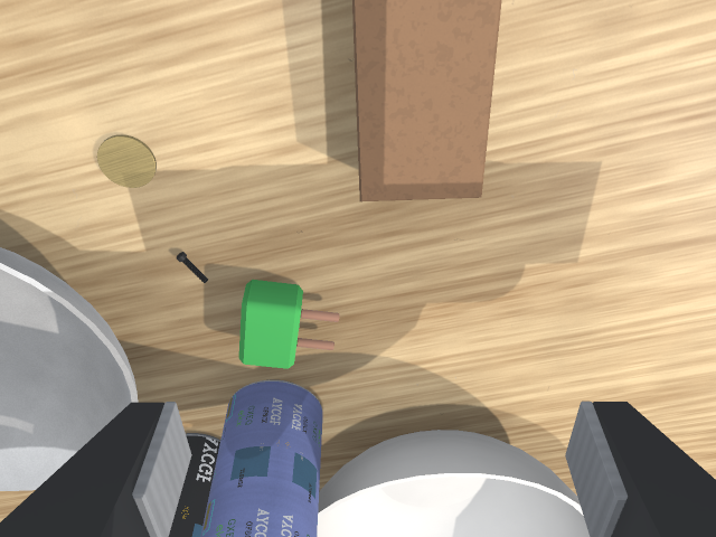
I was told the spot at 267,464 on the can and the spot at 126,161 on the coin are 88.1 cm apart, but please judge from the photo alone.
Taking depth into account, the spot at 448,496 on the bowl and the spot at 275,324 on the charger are 19.2 cm apart.
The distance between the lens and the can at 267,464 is 28.1 cm.
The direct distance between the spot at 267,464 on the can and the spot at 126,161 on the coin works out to 14.9 cm.
